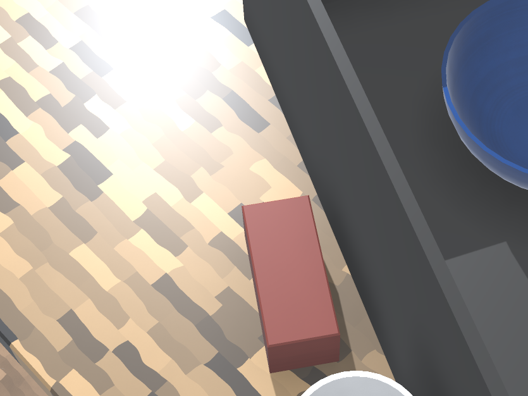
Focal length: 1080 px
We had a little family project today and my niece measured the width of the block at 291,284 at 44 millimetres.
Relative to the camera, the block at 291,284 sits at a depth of 647 millimetres.
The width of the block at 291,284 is 44 millimetres.
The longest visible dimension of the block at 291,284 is 104 millimetres.
